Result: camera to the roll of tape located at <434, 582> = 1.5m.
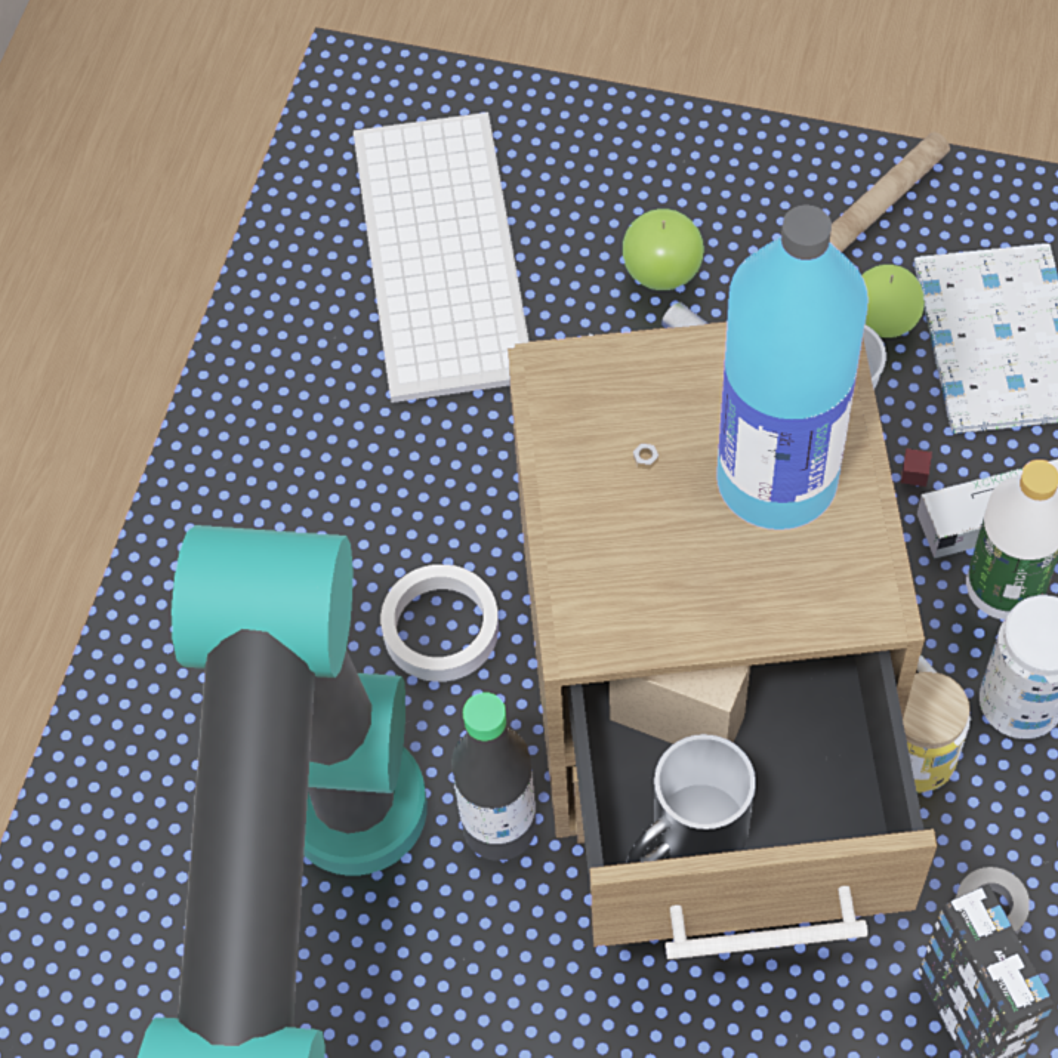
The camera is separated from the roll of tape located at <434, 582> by 1.5m.
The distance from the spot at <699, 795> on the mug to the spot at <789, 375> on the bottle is 0.3m.
